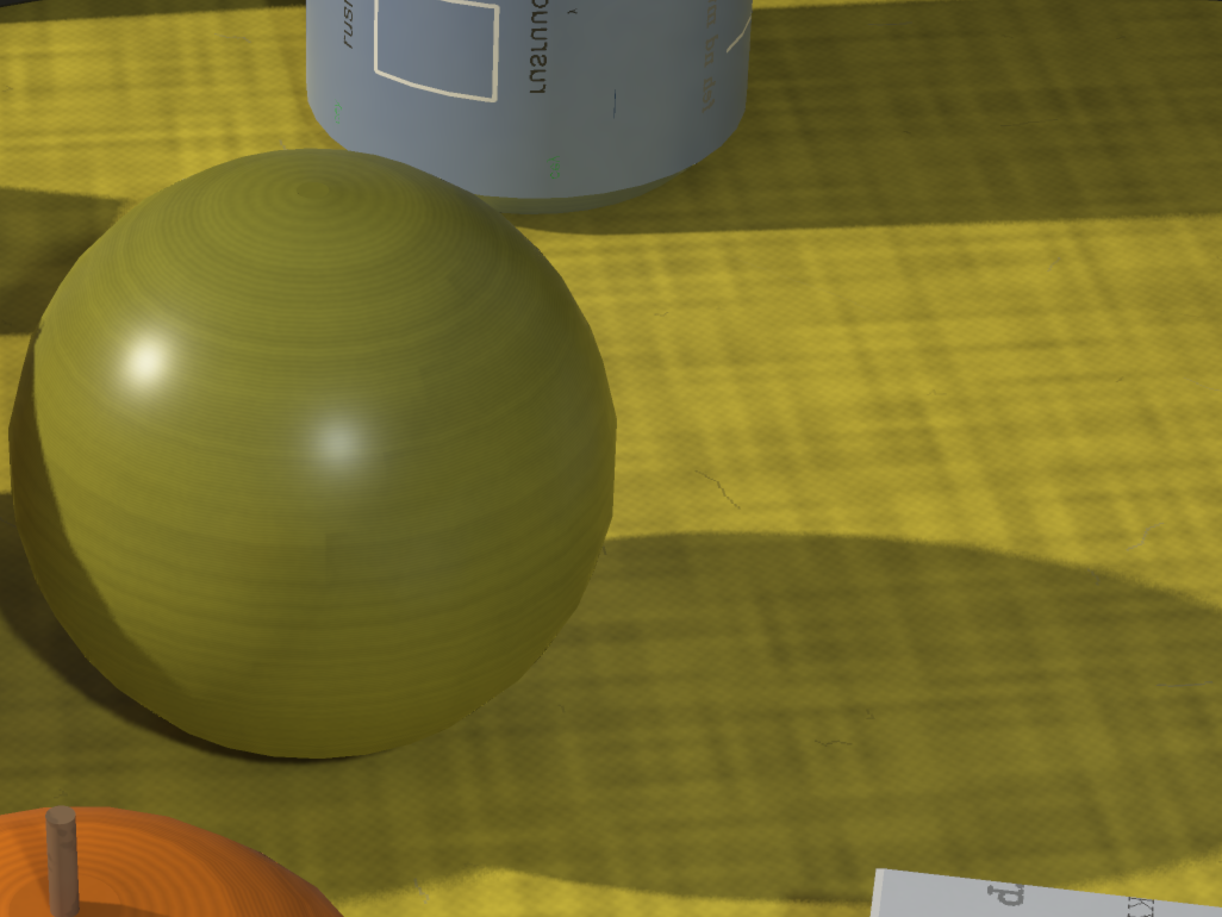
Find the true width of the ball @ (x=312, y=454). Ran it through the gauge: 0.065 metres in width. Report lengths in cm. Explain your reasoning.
Real size ≈ 6.5 cm, as given
Answer: 6.5 cm
